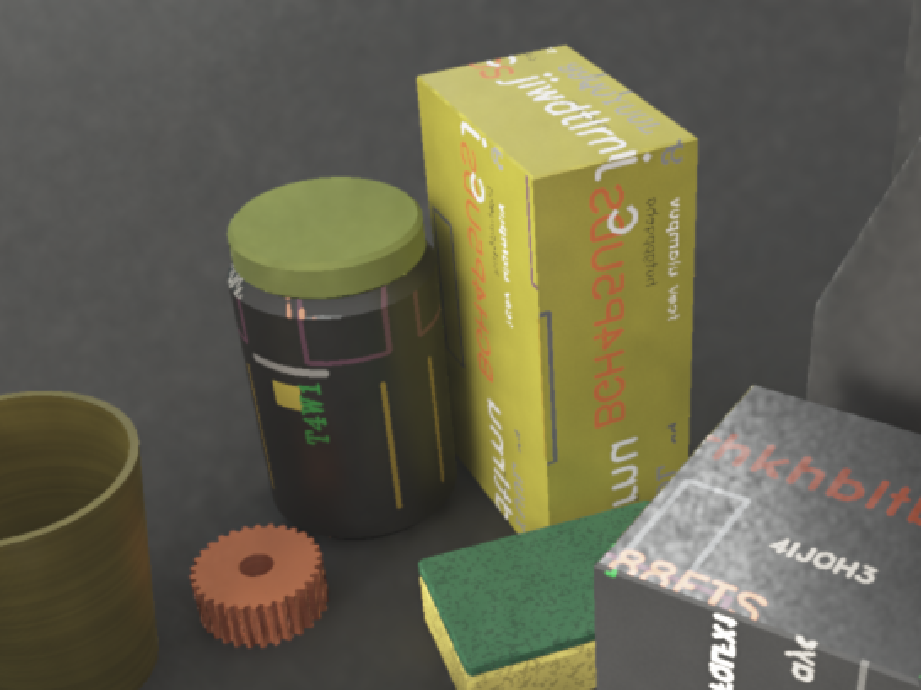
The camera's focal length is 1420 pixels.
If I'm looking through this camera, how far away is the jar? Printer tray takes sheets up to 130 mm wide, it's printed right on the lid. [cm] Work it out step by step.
True size: about 14.3 cm
Edges: (322, 180), (358, 539)
Size in pixels = sqrt((358 - 322)^2 + (539 - 180)^2) = 361 px
Distance from the camera = focal length * true size / size in pixels = 1420 * 14.3 / 361 = 56.2 cm
